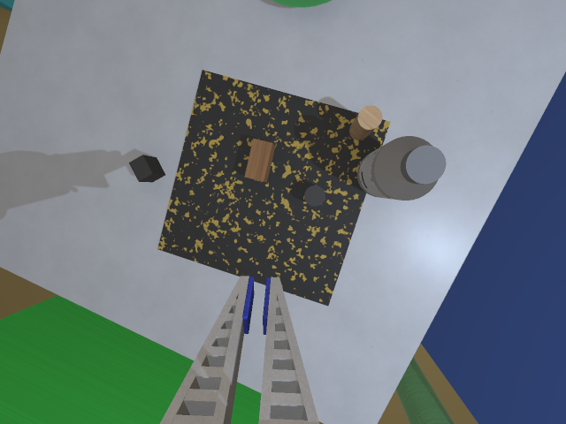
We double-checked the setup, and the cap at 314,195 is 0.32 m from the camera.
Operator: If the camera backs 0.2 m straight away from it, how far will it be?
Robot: That comes to 0.52 m.
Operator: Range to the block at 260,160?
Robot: It's 0.32 m away.
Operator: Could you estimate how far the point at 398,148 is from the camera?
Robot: The depth is 0.23 m.
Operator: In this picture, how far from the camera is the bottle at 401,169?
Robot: 0.22 m.
